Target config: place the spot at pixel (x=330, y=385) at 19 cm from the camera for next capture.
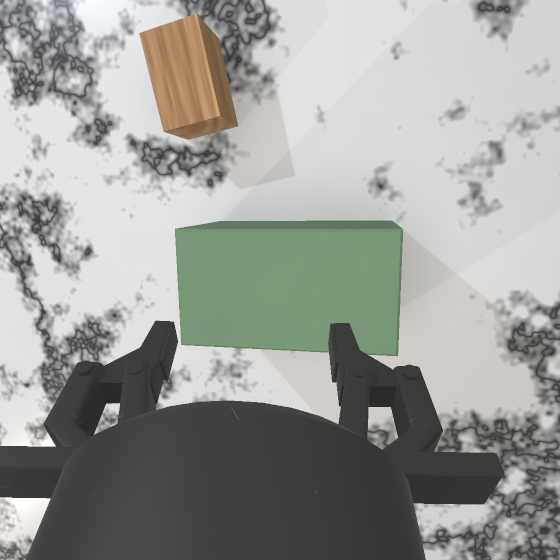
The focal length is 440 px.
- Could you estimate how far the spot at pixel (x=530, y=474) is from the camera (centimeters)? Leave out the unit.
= 26.2
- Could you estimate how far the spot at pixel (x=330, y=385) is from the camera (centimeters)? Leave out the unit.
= 27.5
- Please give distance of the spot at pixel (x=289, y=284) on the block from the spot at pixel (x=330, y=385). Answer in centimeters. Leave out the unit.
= 10.6
